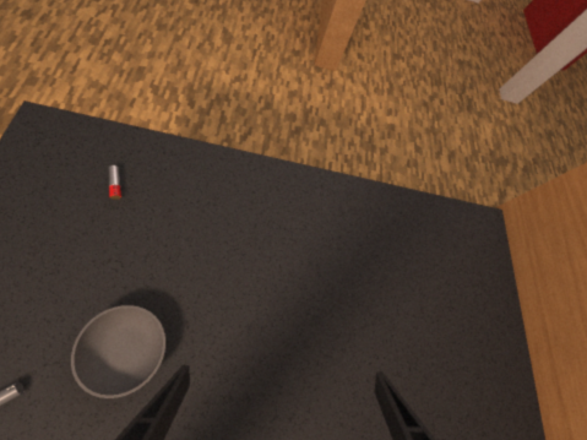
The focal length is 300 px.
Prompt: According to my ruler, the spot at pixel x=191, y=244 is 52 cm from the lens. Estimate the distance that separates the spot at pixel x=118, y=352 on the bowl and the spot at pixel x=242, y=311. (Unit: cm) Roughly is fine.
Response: Approx. 19 cm.

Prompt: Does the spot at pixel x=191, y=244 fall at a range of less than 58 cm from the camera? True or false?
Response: True.

